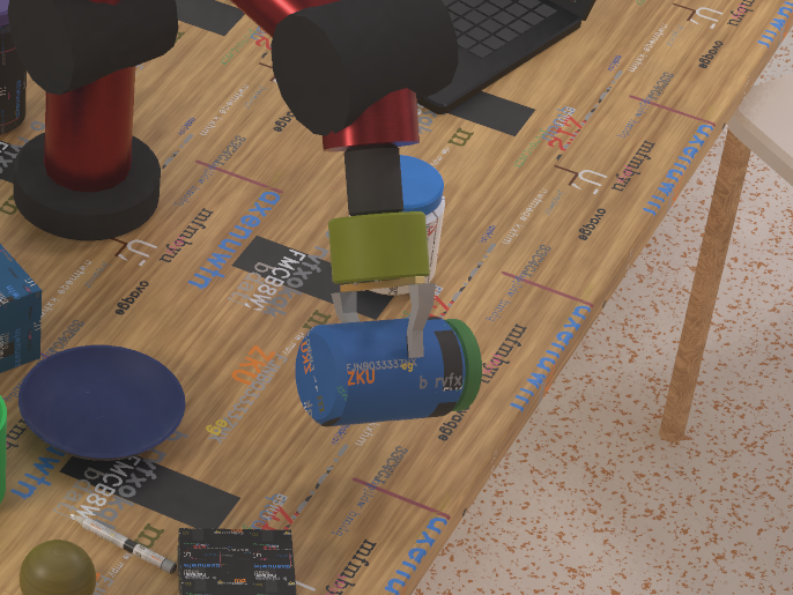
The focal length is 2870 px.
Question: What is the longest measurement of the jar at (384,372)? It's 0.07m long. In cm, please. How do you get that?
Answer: Physical size ≈ 7.0 cm, as given
There's nothing to calculate: the length is 7.0 cm.
